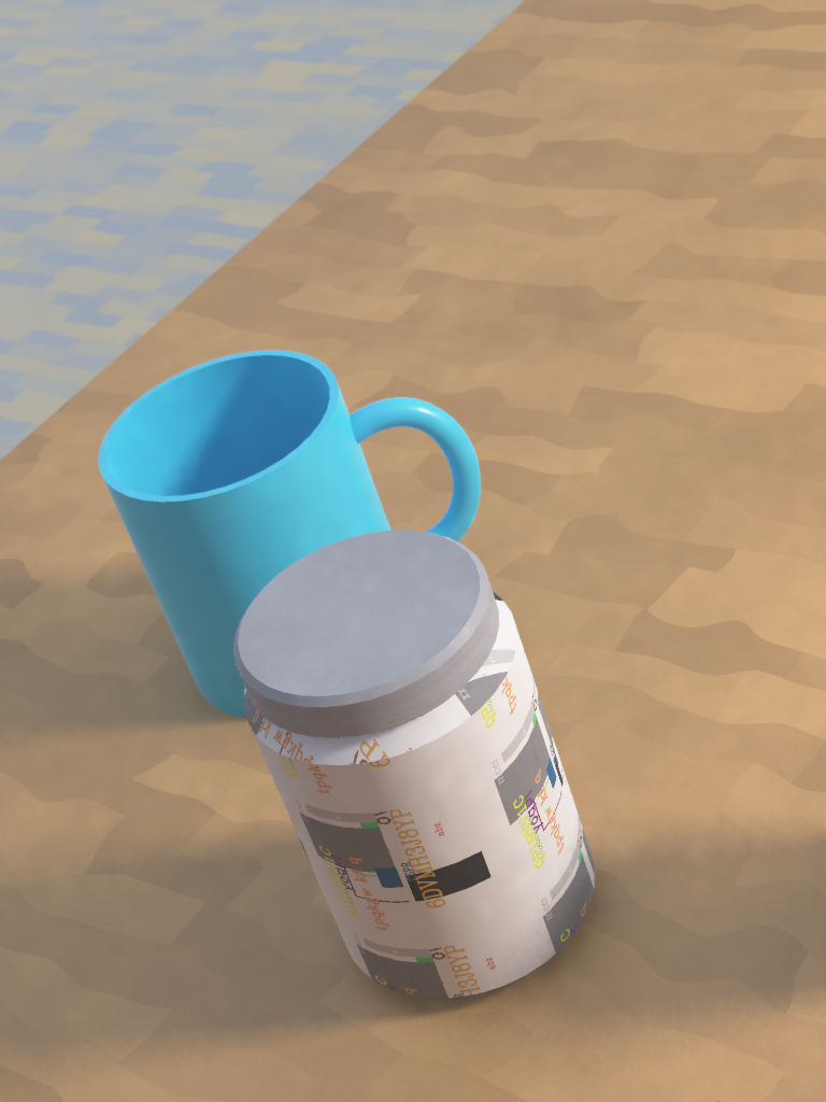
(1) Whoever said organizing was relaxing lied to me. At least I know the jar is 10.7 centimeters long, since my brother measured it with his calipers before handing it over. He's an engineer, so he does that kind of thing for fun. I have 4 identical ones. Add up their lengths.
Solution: 42.8 centimeters.
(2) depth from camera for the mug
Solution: 56.1 centimeters.
